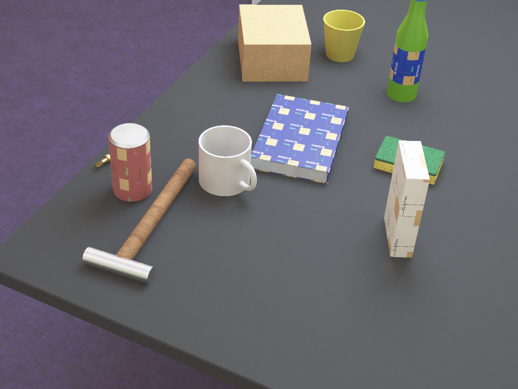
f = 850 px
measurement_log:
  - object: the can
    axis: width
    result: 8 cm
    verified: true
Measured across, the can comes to 8 cm.
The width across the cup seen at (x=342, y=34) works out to 9 cm.
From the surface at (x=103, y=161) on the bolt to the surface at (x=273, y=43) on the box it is 53 cm.
